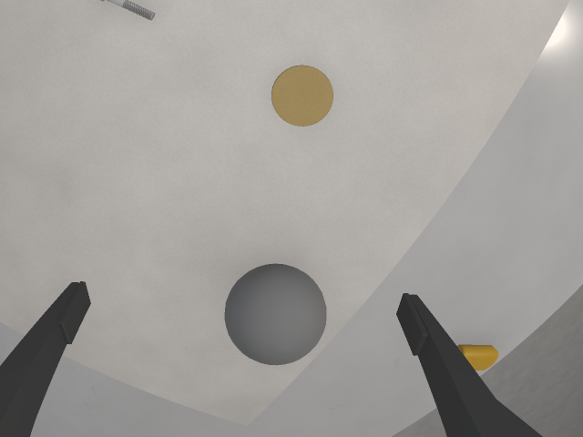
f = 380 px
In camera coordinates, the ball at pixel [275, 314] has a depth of 12 centimeters.
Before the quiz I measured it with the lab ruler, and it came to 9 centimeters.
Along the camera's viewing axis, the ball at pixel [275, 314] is 9 centimeters out.
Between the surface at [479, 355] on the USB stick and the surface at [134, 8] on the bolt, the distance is 17 centimeters.
